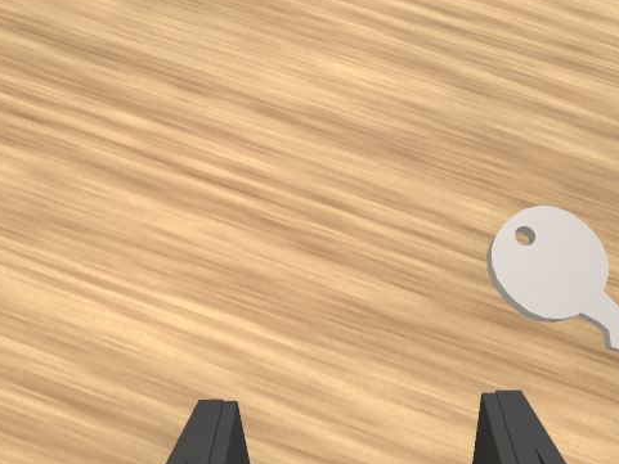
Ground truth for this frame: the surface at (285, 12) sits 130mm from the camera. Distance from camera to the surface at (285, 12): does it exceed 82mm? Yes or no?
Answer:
yes
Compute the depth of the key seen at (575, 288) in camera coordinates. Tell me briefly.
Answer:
Seen from the camera, the key seen at (575, 288) lies at a depth of 104mm.
